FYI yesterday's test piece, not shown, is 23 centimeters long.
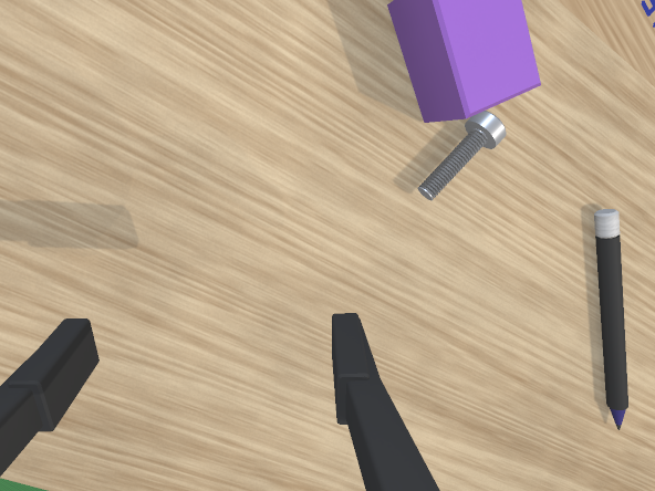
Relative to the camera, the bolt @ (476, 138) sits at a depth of 18.3 centimeters.
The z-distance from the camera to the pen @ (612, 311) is 22.3 centimeters.
